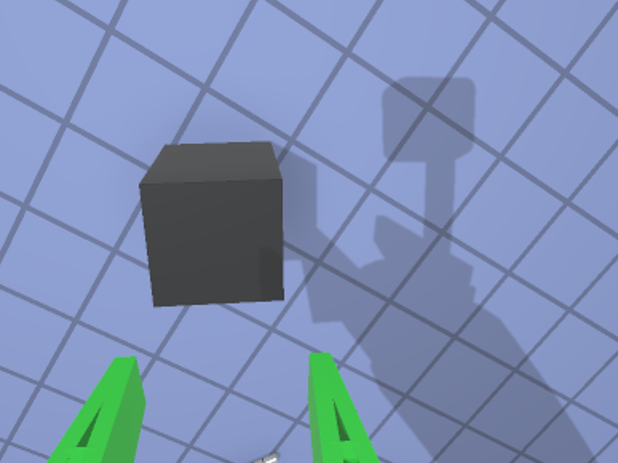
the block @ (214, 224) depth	20.2 cm
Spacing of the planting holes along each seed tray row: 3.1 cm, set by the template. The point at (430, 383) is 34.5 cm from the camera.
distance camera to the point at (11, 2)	22.6 cm
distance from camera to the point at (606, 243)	32.1 cm
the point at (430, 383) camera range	34.5 cm
